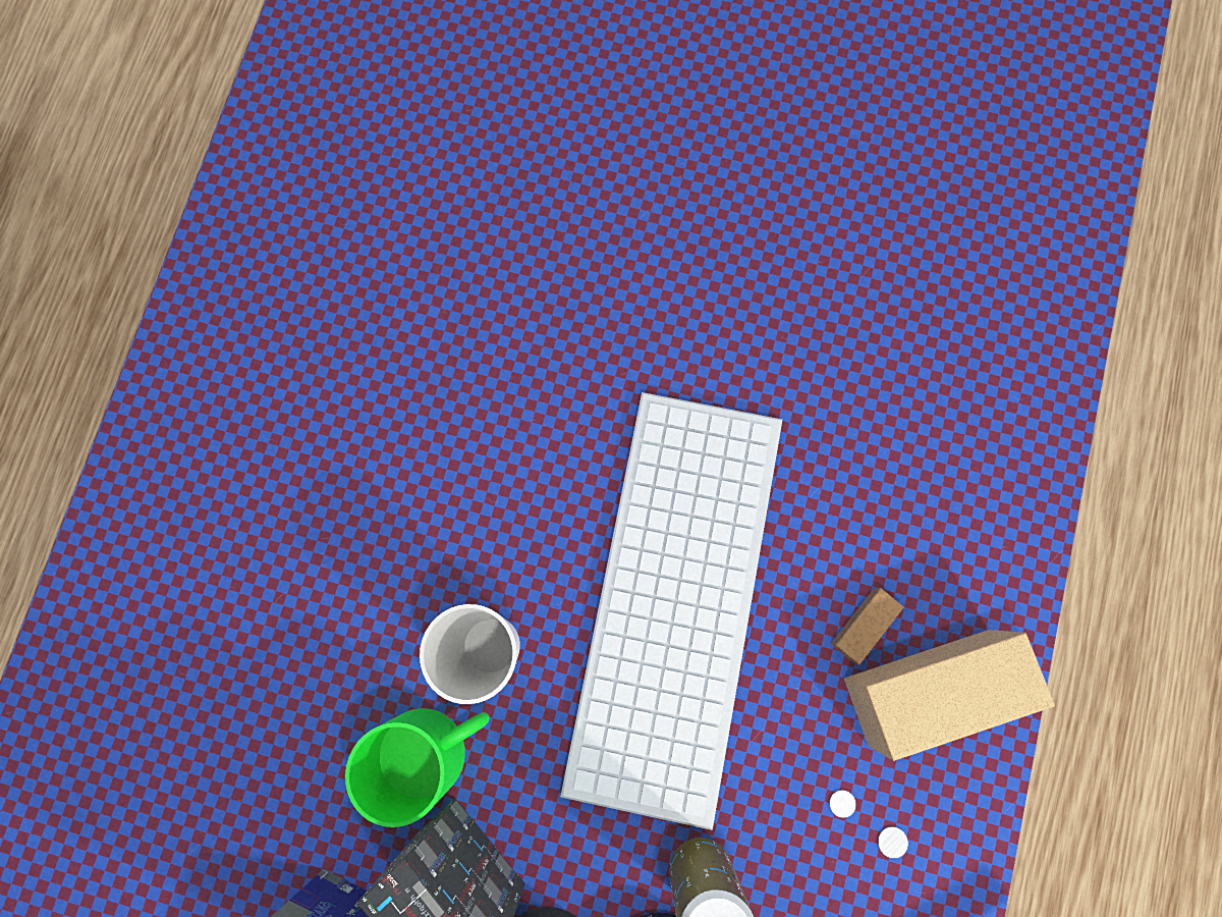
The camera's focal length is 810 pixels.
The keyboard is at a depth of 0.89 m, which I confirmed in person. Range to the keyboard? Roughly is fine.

Depth: 0.89 m.

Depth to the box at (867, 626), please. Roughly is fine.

0.88 m.

